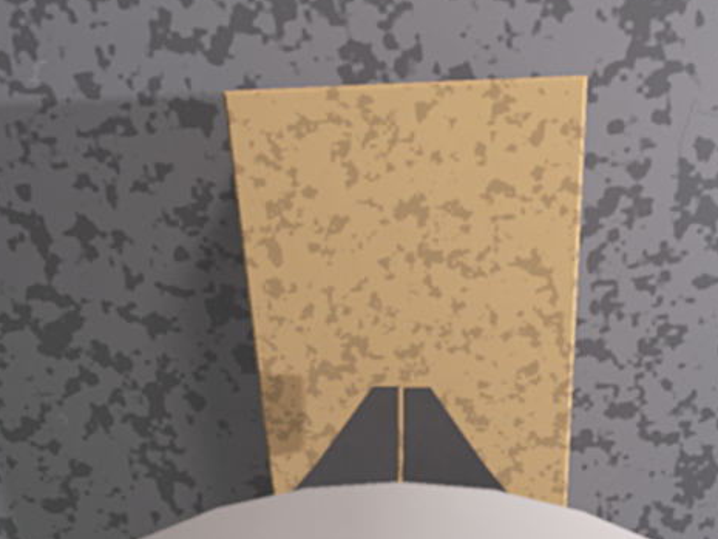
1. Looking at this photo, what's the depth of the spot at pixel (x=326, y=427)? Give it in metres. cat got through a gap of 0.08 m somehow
~0.12 m
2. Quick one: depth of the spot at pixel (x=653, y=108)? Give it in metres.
~0.134 m
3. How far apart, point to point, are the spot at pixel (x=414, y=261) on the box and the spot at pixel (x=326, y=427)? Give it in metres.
~0.042 m
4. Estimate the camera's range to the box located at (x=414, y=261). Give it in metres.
~0.108 m
